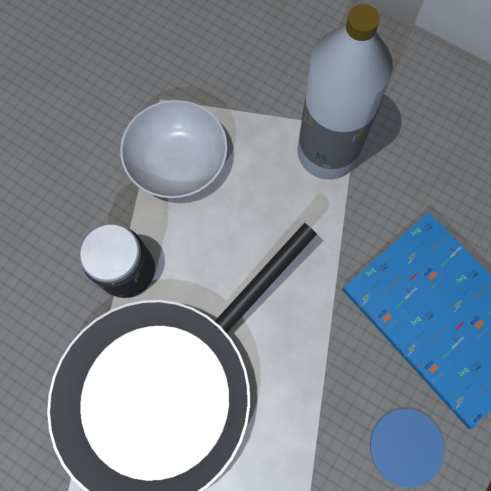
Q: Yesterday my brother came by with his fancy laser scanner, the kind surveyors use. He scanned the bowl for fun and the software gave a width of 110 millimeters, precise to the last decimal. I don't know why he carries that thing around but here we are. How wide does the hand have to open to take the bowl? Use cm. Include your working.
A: True span ≈ 11.0 cm, as given
Answer: 11.0 cm
